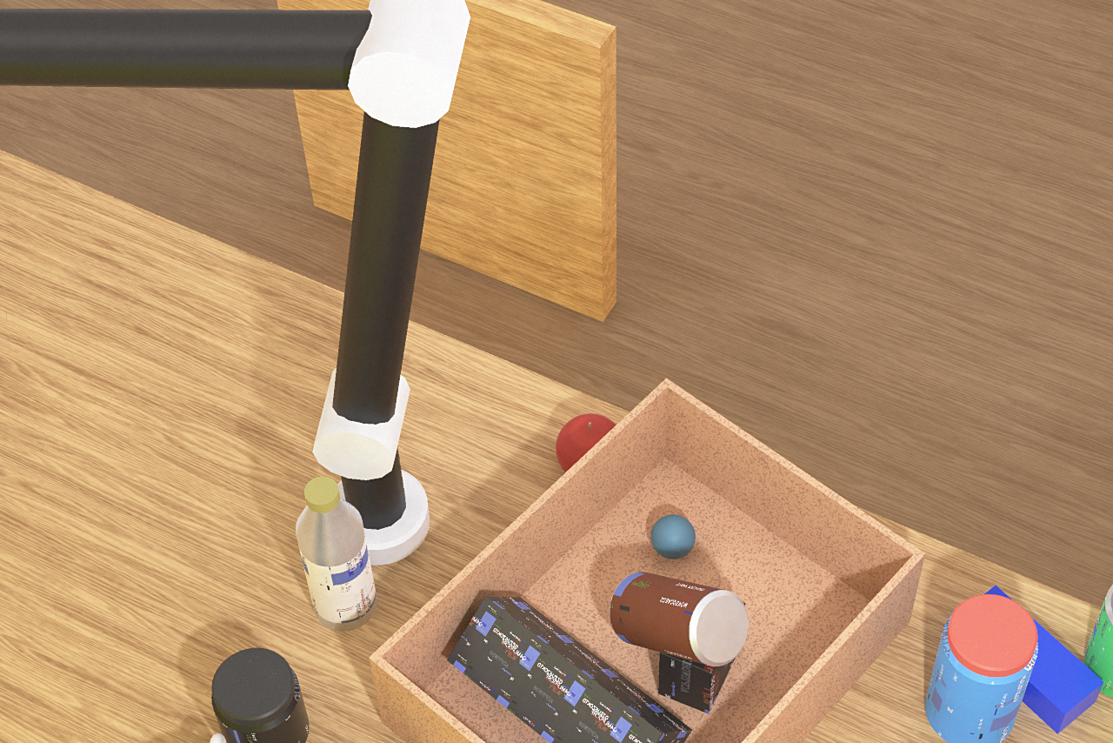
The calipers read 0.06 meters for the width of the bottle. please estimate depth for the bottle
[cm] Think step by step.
Real size ≈ 6.0 cm, as given
Endpoints: (303, 560), (366, 546)
Apparent size = √((366 - 303)² + (560 - 546)²) = 65 px
Focal length ≈ 1980 px
Depth = focal length · real size / apparent size = 1980 · 6.0 / 65 = 182.8 cm
